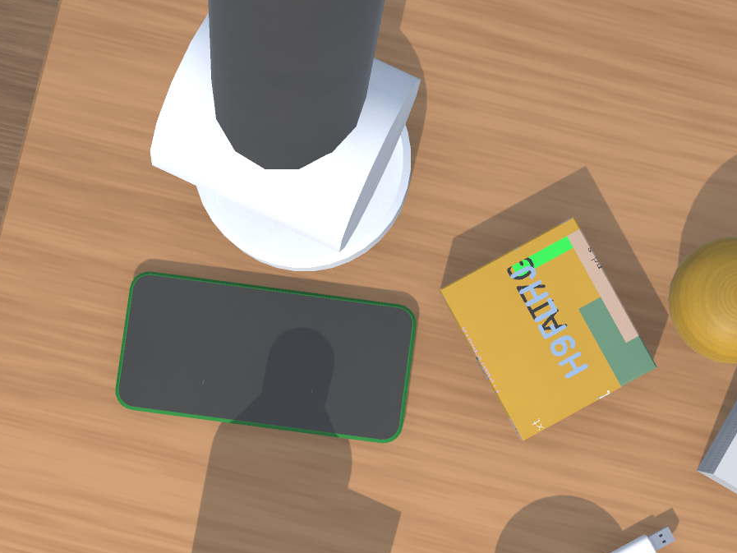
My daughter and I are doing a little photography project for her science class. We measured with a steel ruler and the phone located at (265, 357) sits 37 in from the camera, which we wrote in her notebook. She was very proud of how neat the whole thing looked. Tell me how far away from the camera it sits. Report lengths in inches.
37 in

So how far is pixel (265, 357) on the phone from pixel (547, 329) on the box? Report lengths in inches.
Around 5.8 in

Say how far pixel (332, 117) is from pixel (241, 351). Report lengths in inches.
Around 9.9 in

